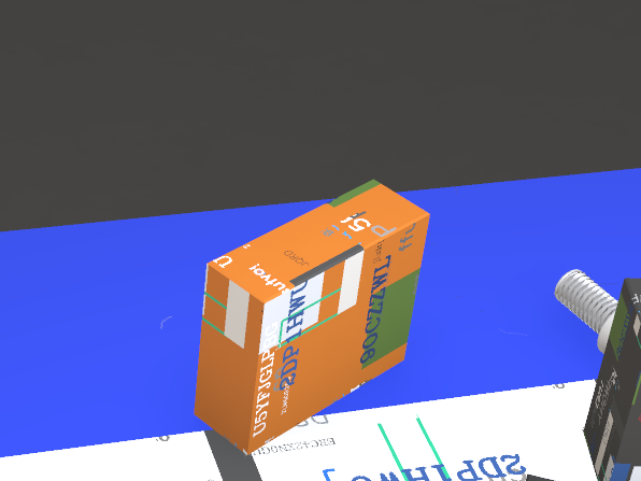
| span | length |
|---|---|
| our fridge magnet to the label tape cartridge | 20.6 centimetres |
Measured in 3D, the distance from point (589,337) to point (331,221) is 14.3 centimetres.
